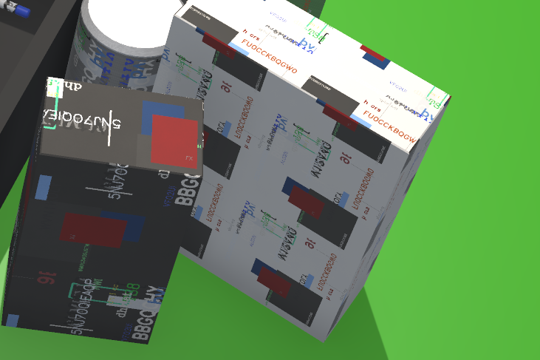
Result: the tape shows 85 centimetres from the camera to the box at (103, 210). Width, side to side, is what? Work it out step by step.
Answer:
Distance from the camera = 85.0 cm (as stated)
Opposite edges: (20, 200), (187, 225)
Size in the image = sqrt((187 - 20)^2 + (225 - 200)^2) = 169 px
Focal length ≈ 1800 px
Real size = distance from the camera * size in the image / focal length = 85.0 * 169 / 1800 = 8.0 cm
